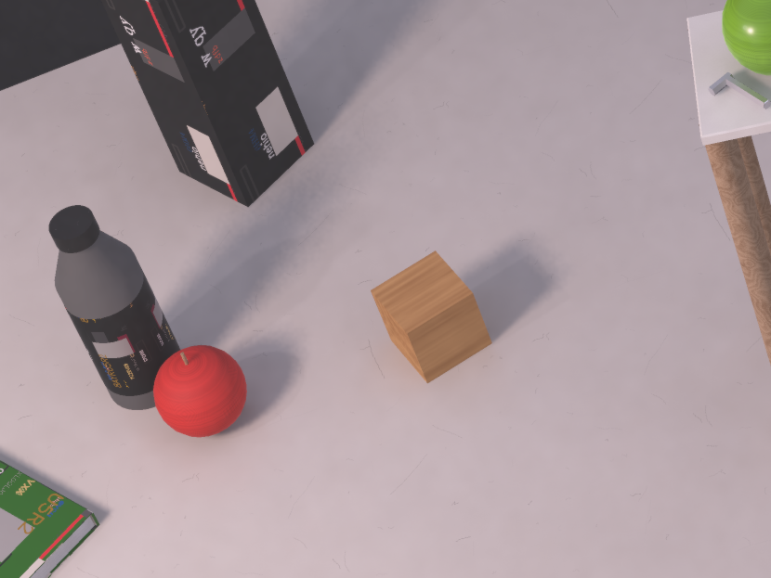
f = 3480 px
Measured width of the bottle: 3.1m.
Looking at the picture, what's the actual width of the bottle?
3.1m can't be right. It looks like about 0.05m.
